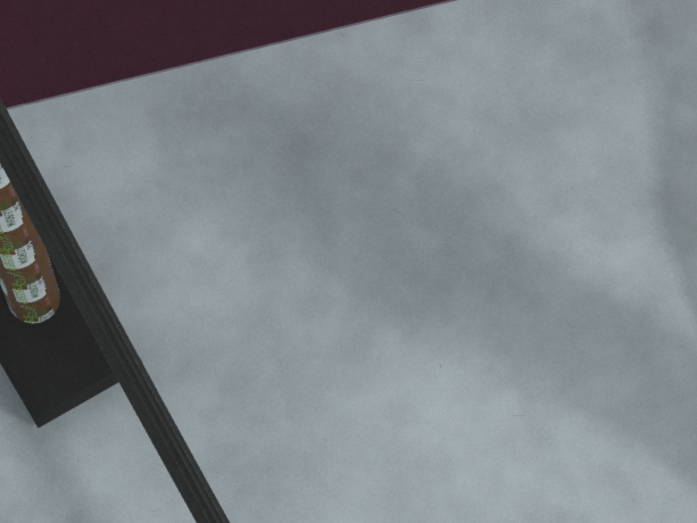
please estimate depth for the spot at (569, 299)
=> Seen from the camera, the spot at (569, 299) lies at a depth of 113.6 cm.
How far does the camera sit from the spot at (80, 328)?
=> The z-distance from the camera to the spot at (80, 328) is 110.9 cm.
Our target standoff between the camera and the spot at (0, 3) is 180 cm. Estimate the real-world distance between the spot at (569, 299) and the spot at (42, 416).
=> The distance from the spot at (569, 299) to the spot at (42, 416) is 26 cm.
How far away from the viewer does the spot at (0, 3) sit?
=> Seen from the camera, the spot at (0, 3) lies at a depth of 163.9 cm.
